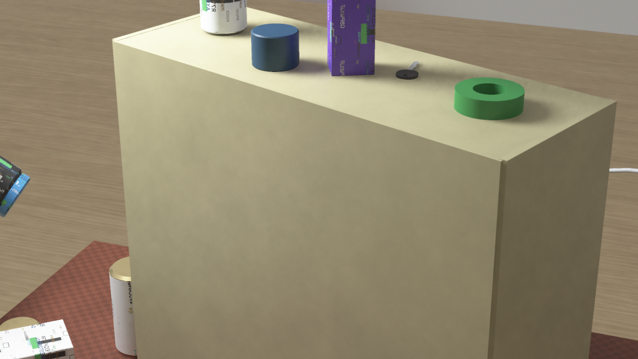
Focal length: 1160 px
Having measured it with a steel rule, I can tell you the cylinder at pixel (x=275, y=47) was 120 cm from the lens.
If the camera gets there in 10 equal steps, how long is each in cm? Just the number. 12
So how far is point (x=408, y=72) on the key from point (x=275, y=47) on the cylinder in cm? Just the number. 14
